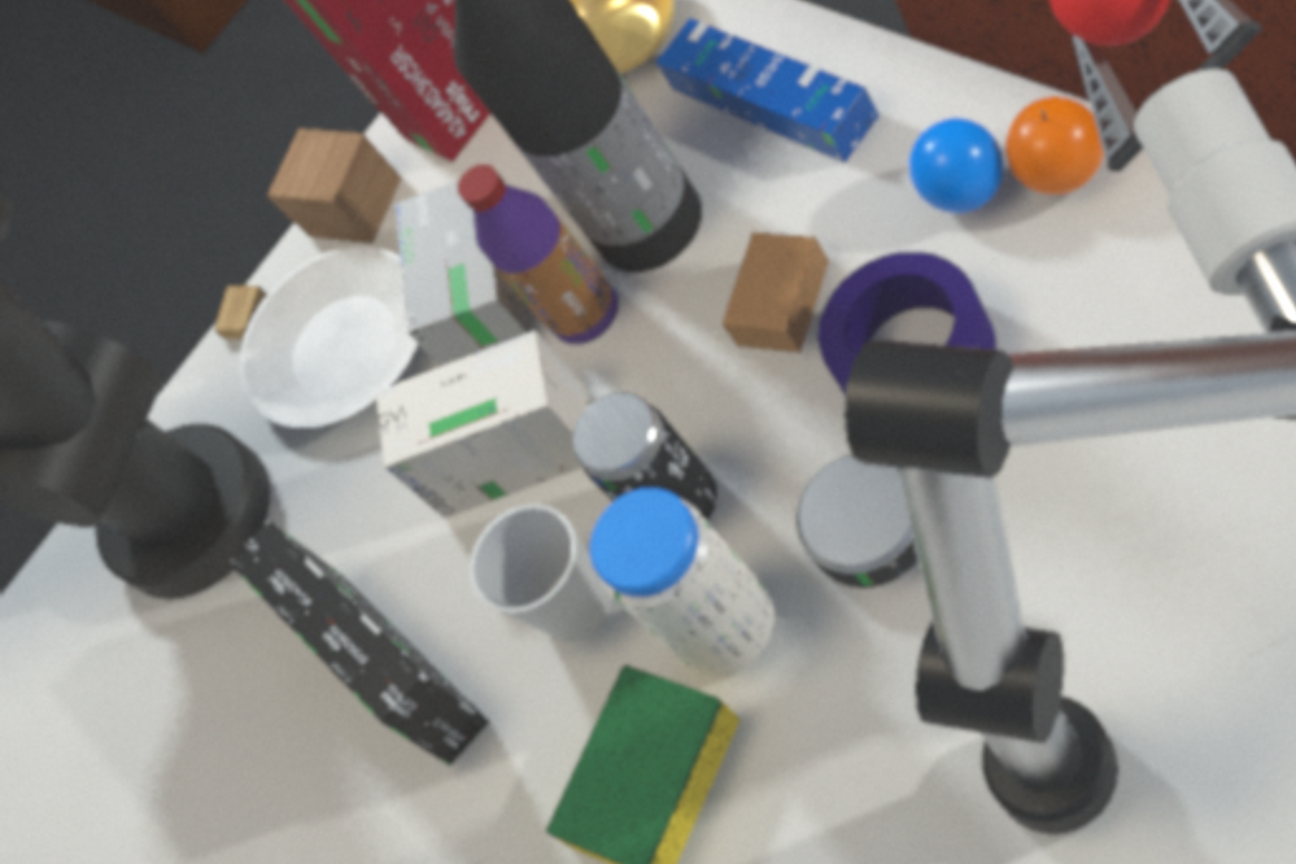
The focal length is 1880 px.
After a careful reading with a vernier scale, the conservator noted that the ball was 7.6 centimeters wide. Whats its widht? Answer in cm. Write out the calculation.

Real span = 7.6 cm (from the question)
So the width is 7.6 cm.
